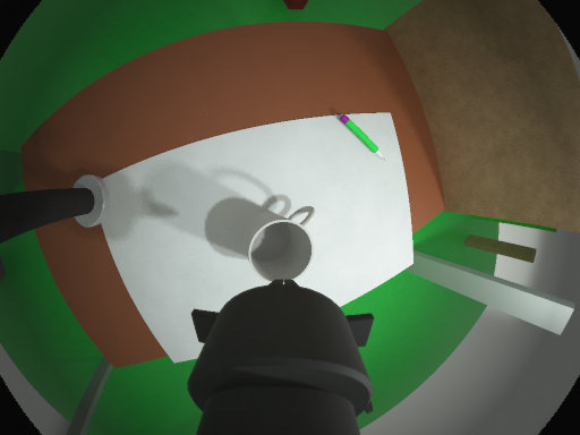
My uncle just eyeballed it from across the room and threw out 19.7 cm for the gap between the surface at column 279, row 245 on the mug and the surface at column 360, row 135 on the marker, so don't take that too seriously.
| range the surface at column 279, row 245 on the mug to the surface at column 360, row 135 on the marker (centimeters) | 26.4 |
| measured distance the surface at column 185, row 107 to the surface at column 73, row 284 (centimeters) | 42.4 |
